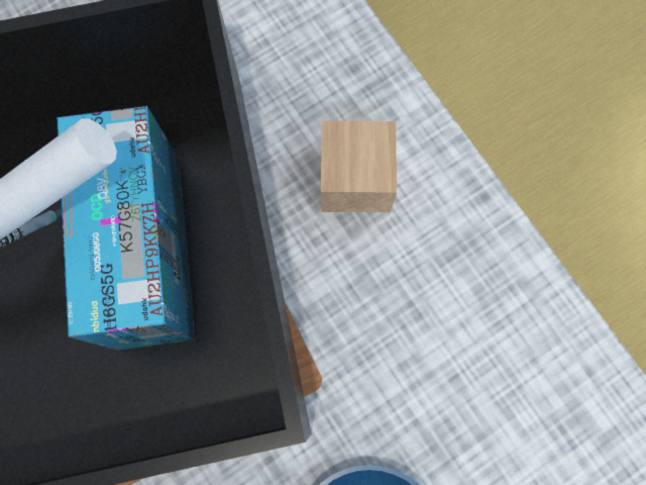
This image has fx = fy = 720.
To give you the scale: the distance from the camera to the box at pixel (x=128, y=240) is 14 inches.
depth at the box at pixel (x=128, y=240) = 14 inches
